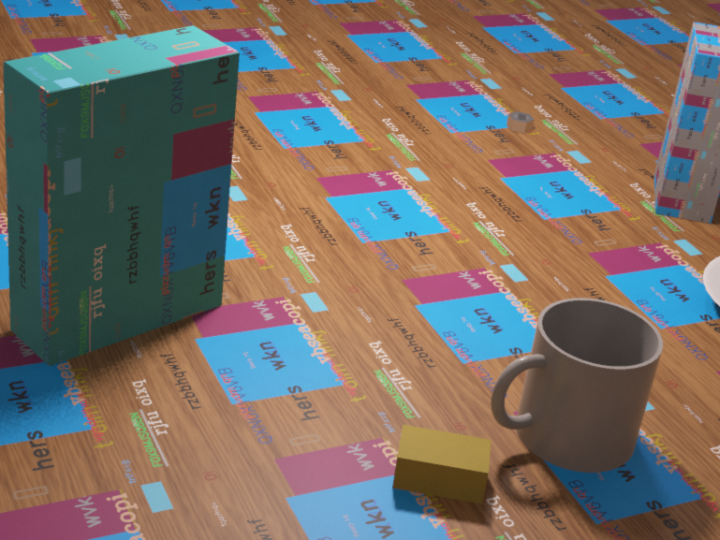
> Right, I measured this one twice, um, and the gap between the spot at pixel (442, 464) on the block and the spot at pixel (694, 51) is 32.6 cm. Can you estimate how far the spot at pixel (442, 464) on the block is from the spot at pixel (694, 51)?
32.6 cm
